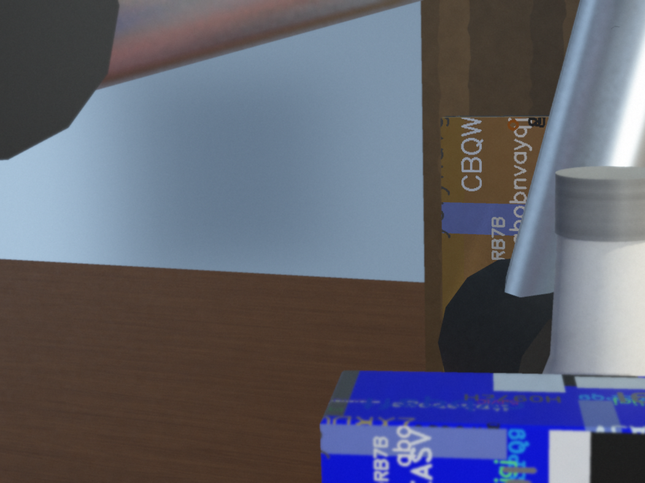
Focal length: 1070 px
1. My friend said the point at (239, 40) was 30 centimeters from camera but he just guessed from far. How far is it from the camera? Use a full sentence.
The distance between the lens and the point at (239, 40) is 35.5 centimeters.
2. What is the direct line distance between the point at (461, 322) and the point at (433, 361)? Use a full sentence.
Between the point at (461, 322) and the point at (433, 361), the distance is 320.1 centimeters.
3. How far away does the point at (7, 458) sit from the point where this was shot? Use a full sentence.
The camera sees the point at (7, 458) at a depth of 310.1 centimeters.
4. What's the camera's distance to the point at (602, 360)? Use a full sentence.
The distance between the lens and the point at (602, 360) is 29.9 centimeters.
